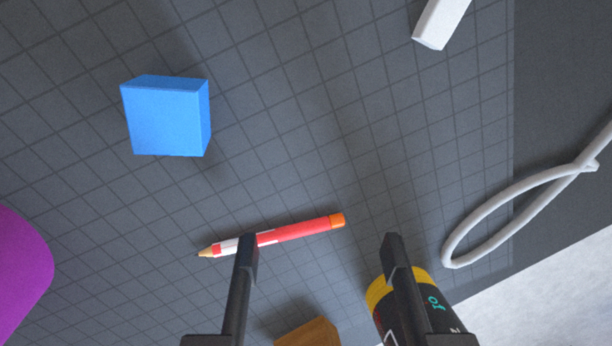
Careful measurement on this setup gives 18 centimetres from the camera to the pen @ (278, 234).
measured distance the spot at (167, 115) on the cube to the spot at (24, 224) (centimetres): 12
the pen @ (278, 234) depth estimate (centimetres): 18
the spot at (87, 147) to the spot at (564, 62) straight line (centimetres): 27
